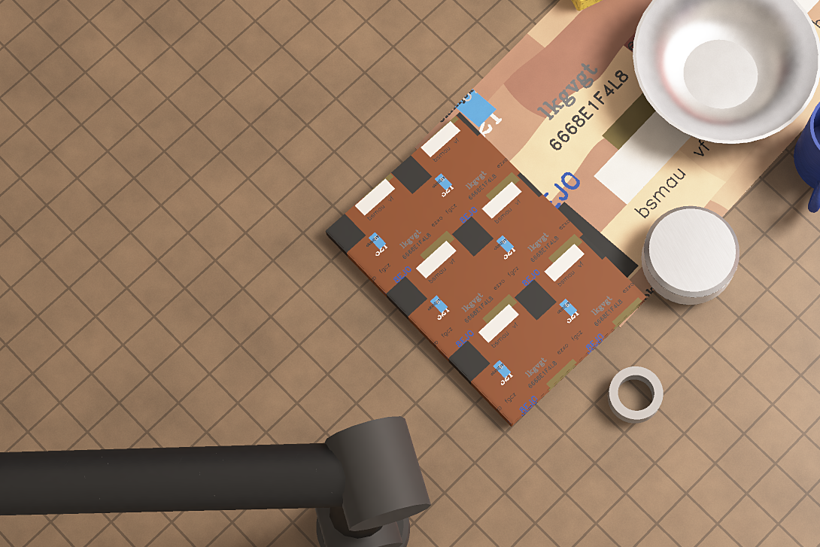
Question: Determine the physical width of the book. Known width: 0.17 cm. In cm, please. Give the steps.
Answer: 0.17 cm can't be right, so I'll go by the picture.
Depth ≈ 142.8 cm
Edge pixels: (418, 330), (551, 202)
Size in the image = √((551 − 418)² + (330 − 202)²) = 185 px
Focal length ≈ 1590 px
True size = depth × size in the image / focal length = 142.8 × 185 / 1590 = 16.6 cm
